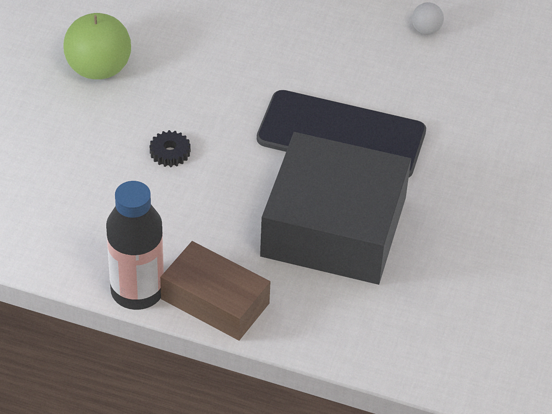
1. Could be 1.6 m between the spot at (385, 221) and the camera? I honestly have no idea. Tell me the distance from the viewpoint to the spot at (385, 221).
It's about 1.52 m away.
